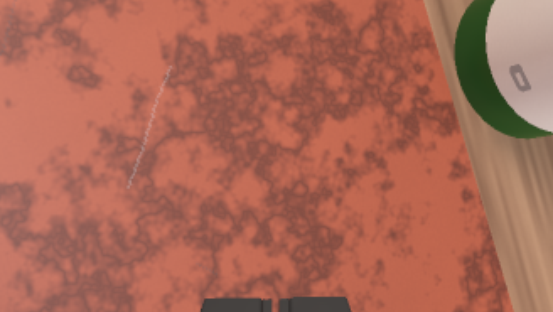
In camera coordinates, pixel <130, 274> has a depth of 184 millimetres.
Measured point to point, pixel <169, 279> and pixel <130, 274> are 9 millimetres apart.
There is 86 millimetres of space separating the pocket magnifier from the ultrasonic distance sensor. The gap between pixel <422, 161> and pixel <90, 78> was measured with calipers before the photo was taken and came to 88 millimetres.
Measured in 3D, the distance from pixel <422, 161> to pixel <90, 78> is 88 millimetres.
